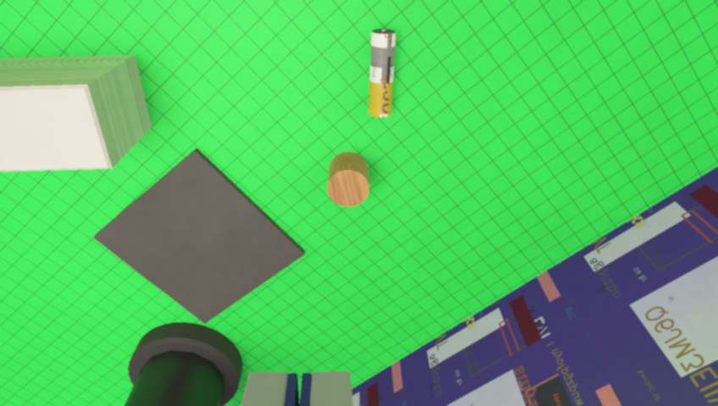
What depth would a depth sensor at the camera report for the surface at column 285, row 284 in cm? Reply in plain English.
The z-distance from the camera to the surface at column 285, row 284 is 38.9 cm.

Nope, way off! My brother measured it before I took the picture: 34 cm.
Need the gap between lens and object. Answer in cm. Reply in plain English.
Measured from the camera, the surface at column 285, row 284 is 34 cm away.

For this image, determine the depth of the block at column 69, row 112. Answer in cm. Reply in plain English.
The block at column 69, row 112 is at a depth of 22 cm.

